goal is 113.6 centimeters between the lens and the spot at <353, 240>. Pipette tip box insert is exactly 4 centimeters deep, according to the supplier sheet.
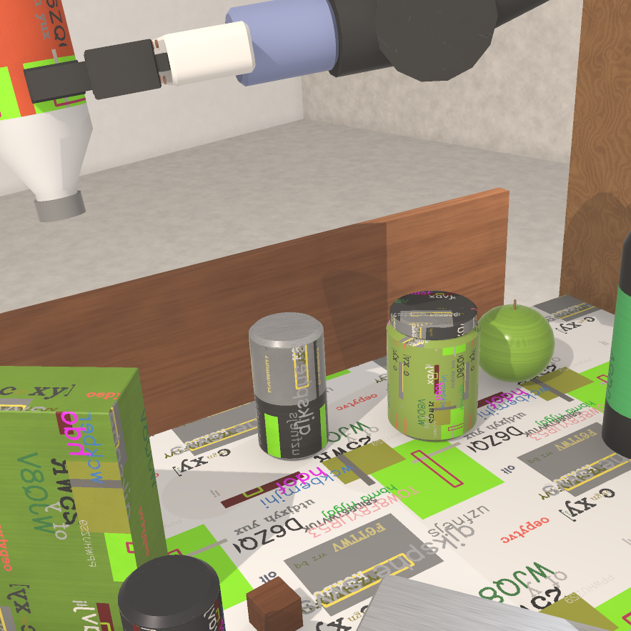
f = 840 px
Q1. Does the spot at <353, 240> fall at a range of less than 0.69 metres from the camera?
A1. No.

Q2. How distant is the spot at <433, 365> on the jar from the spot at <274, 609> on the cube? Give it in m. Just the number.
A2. 0.269

